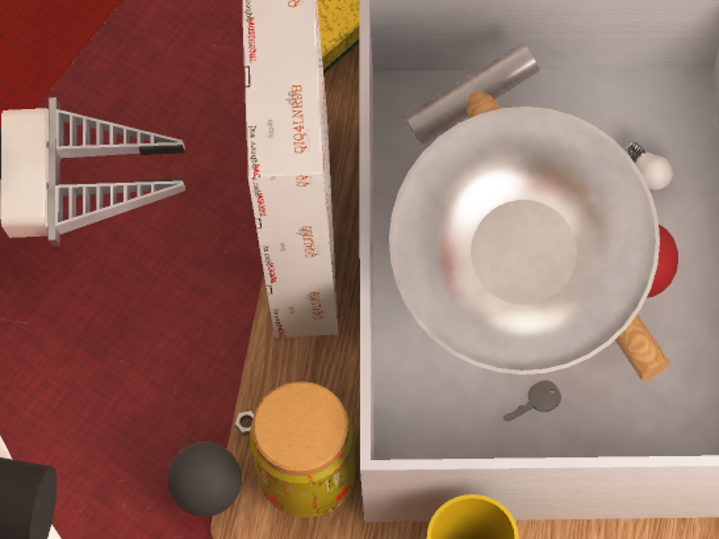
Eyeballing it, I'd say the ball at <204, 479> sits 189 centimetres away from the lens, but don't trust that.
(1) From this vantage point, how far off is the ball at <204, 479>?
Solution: 164 centimetres
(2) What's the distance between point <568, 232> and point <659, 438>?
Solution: 18 centimetres
